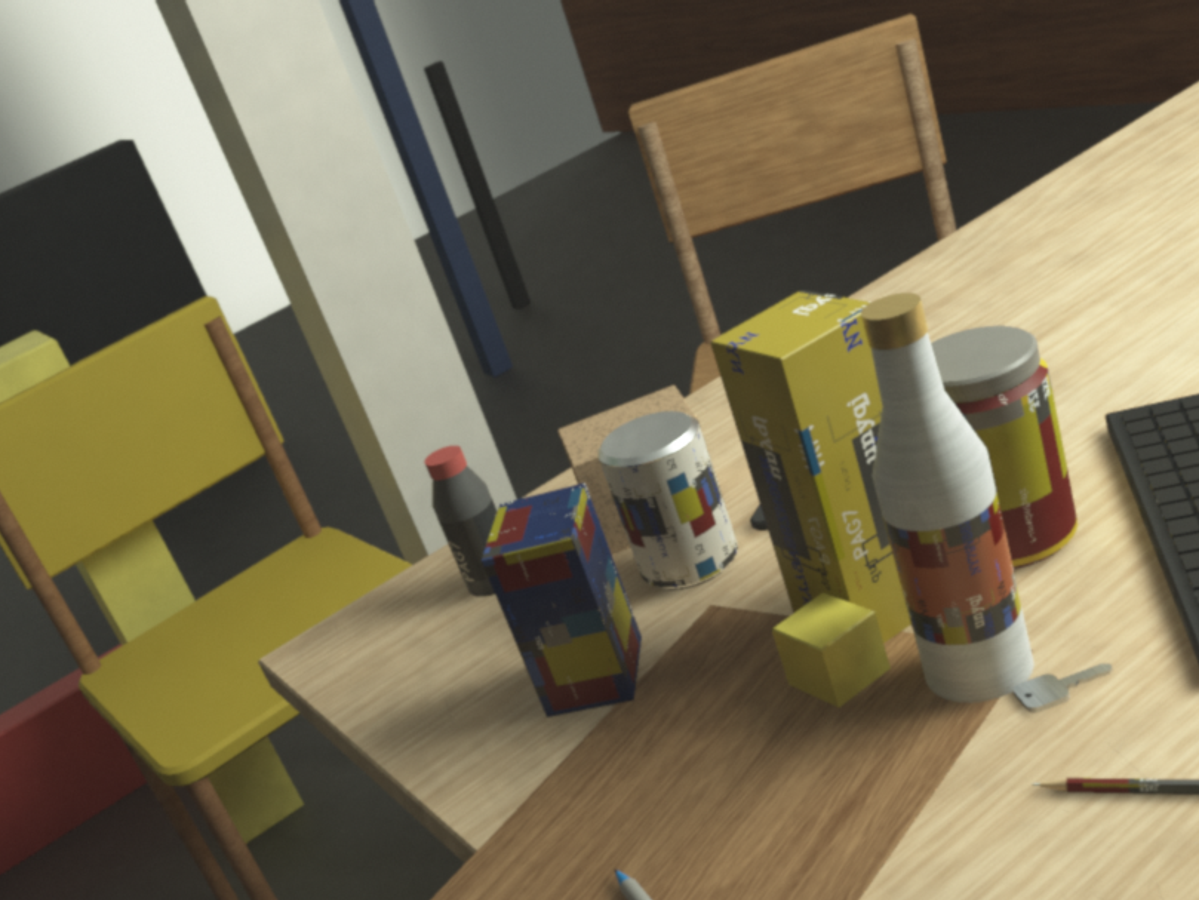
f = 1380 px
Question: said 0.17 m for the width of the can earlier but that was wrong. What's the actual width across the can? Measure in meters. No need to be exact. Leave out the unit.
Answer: 0.07

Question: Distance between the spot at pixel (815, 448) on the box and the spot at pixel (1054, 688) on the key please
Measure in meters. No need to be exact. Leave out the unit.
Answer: 0.18

